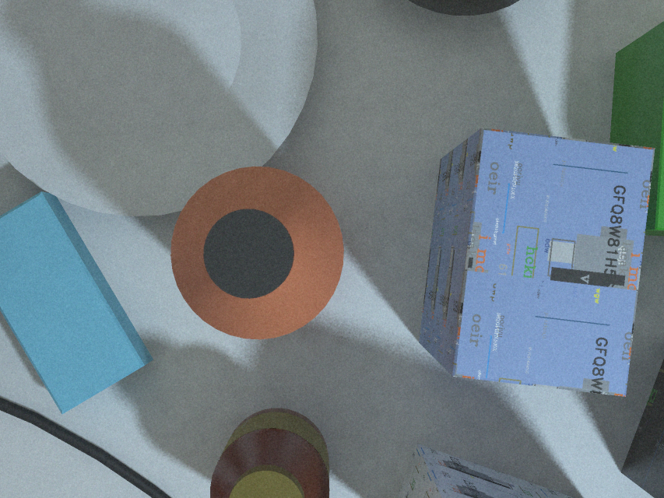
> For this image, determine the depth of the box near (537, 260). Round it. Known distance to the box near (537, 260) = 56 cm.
56 cm from the camera.
